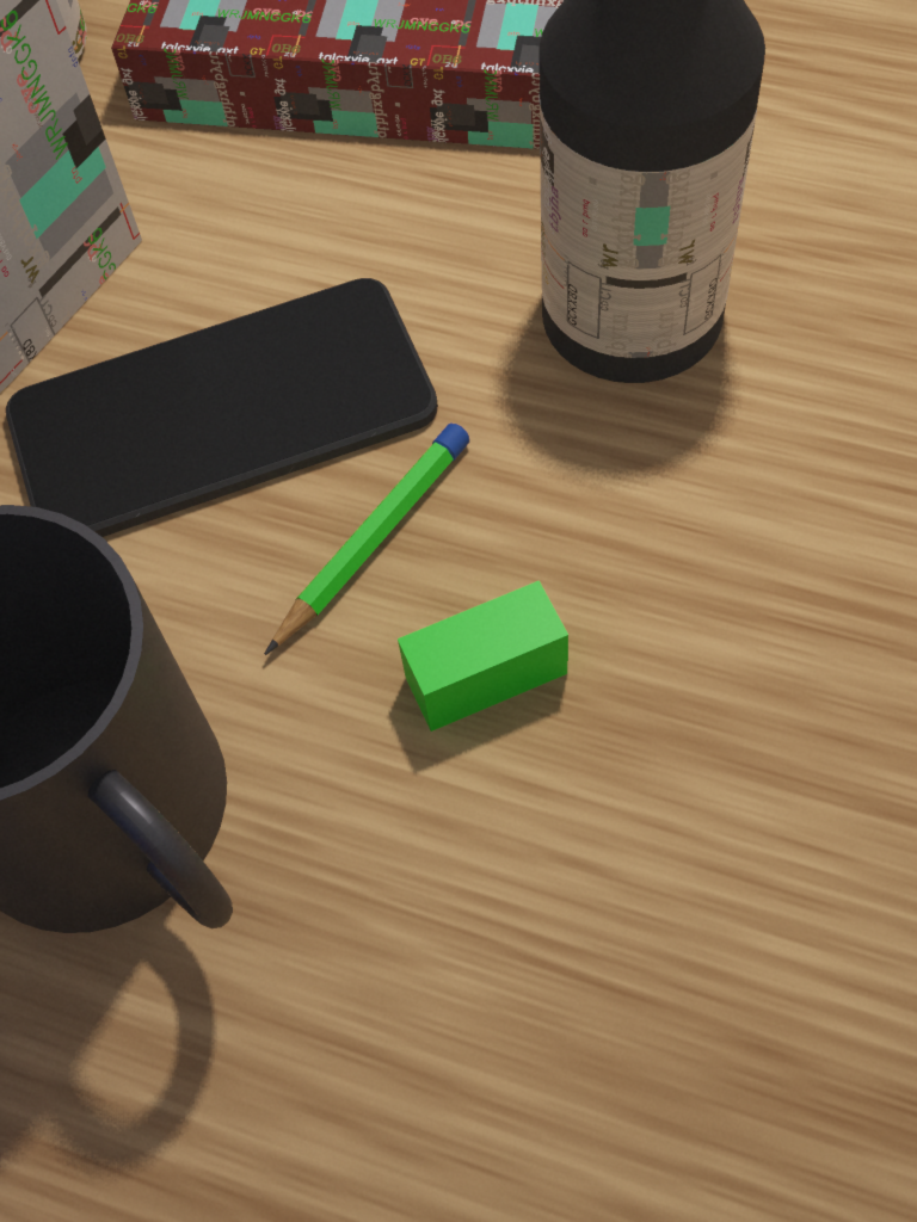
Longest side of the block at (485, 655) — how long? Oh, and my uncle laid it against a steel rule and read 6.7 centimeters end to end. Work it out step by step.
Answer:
Real span: about 6.7 cm (given)
So the length is 6.7 cm.
